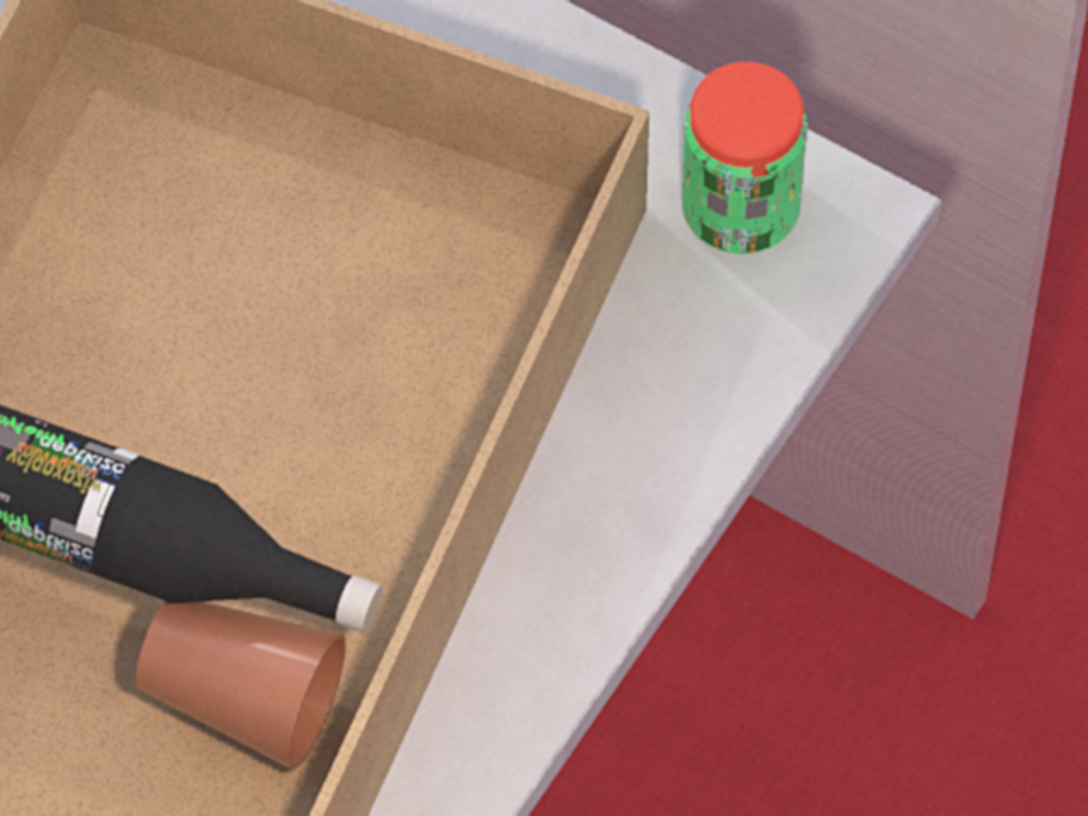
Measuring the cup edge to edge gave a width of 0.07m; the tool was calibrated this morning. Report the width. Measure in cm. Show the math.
Physical size = 7.0 cm (your figure)
There's nothing to calculate: the width is 7.0 cm.
